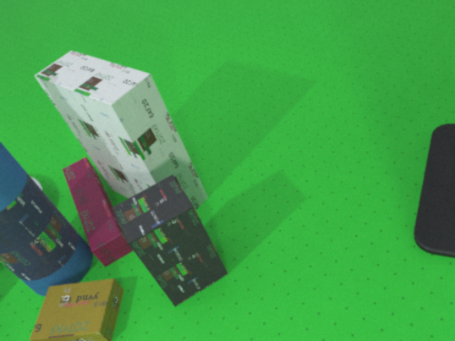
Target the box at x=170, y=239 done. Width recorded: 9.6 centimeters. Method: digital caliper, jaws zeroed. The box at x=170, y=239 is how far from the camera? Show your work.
True size = 9.6 cm (as stated)
Edges: (139, 259), (201, 222)
Size in the image = sqrt((201 - 139)**2 + (259 - 222)**2) = 72 px
Focal length ~ 460 px
Depth = focal length * true size / size in the image = 460 * 9.6 / 72 = 61.3 cm
